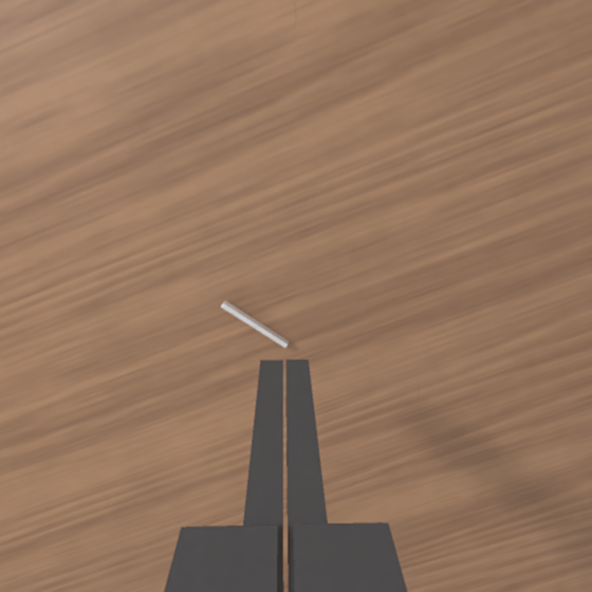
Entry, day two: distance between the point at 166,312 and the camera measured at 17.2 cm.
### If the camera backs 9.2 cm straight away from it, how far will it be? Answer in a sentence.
That comes to 26.4 cm.

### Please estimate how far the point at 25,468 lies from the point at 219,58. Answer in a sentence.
I get 19.6 cm.

